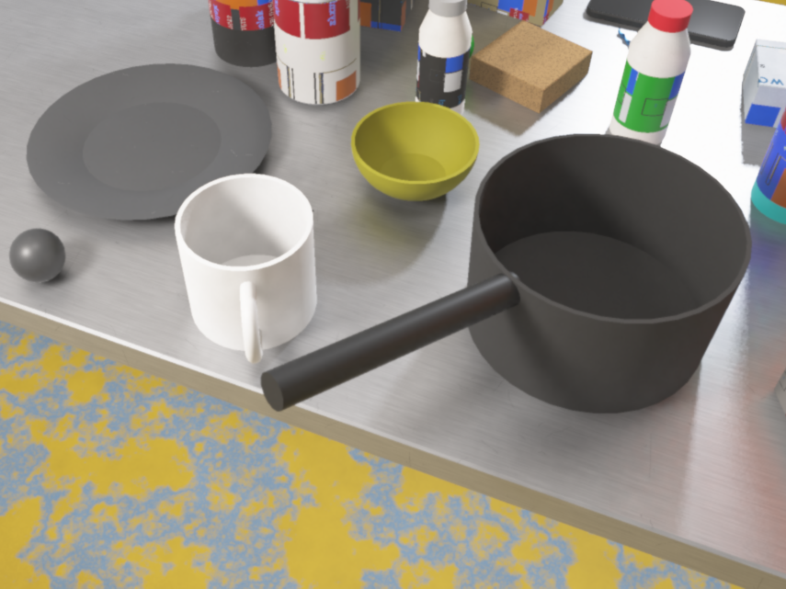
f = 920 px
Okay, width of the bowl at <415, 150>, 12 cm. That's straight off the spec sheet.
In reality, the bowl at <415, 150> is 12 cm wide.
